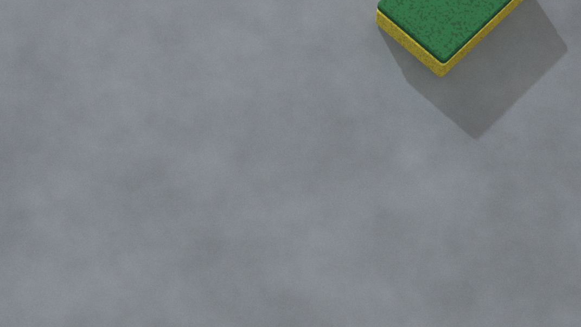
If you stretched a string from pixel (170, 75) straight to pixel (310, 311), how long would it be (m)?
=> 0.177 meters
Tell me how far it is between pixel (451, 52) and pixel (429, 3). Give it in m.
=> 0.036 meters
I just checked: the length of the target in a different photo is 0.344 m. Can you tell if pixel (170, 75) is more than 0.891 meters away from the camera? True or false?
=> true
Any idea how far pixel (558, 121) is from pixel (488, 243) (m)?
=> 0.094 meters
